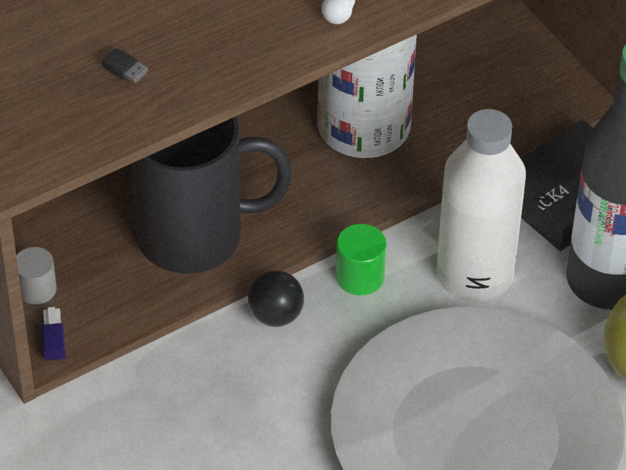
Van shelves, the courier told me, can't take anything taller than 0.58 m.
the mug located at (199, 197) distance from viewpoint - 1.67 m
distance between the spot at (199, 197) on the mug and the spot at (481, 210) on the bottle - 0.19 m
